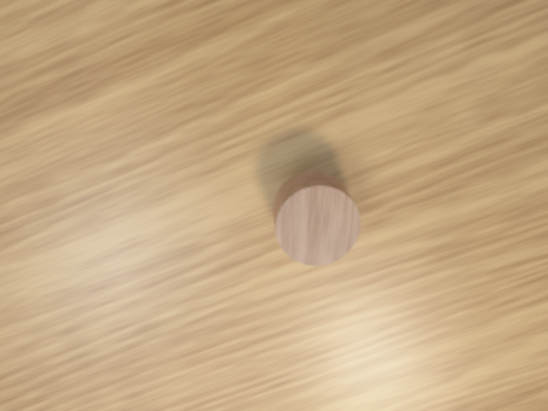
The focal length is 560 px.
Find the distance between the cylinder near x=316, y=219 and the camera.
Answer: Seen from the camera, the cylinder near x=316, y=219 lies at a depth of 0.252 meters.
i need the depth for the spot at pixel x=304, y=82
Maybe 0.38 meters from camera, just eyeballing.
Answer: The spot at pixel x=304, y=82 sits 0.259 meters from the camera.
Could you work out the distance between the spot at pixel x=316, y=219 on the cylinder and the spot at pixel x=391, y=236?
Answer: The segment joining the spot at pixel x=316, y=219 on the cylinder and the spot at pixel x=391, y=236 has a length of 0.052 meters.
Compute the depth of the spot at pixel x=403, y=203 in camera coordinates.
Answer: In camera coordinates, the spot at pixel x=403, y=203 has a depth of 0.278 meters.
